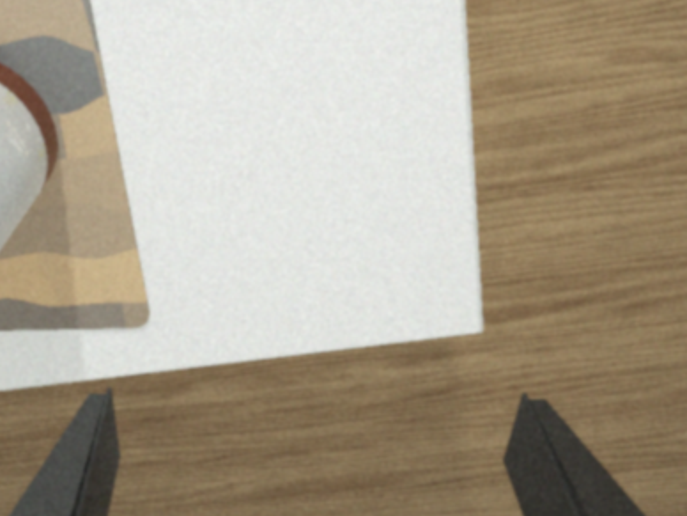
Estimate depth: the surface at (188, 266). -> 31.9 cm
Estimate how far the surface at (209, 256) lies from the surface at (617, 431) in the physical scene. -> 107.7 cm
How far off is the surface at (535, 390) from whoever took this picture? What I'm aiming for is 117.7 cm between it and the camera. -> 117.8 cm
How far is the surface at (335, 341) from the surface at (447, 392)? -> 86.7 cm
